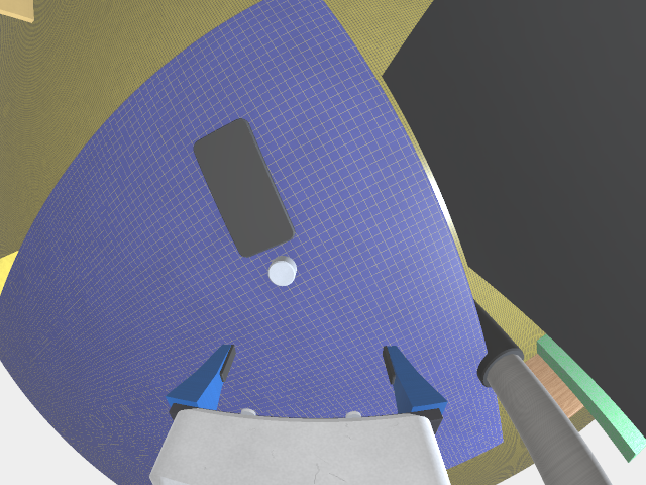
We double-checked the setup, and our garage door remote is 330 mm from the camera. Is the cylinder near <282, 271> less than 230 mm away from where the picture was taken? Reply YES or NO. NO
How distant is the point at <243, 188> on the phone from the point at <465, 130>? 685 mm
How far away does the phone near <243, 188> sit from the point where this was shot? 304 mm
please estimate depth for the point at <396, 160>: 301 mm
